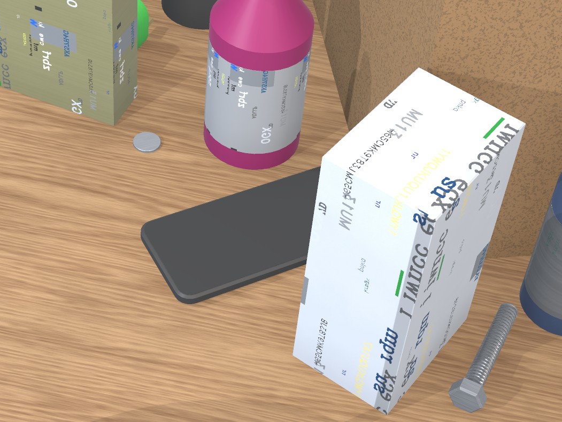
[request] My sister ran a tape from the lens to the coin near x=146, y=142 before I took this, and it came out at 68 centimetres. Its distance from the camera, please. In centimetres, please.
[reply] That's 68 centimetres.
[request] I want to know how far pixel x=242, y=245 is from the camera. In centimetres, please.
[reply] 62.9 centimetres.
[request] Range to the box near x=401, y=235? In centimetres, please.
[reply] That's 49.7 centimetres.
